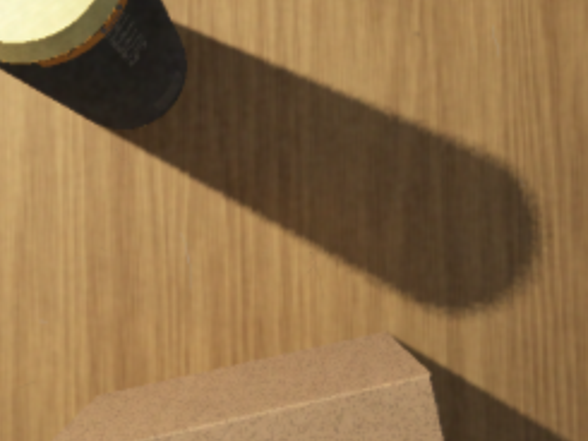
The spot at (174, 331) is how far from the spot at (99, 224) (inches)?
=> 2.2 inches.
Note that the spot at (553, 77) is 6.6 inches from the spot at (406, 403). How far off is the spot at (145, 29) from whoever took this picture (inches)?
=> 8.4 inches.
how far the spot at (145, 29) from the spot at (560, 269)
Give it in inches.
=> 7.9 inches.
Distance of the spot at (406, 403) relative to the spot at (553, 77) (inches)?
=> 6.6 inches.
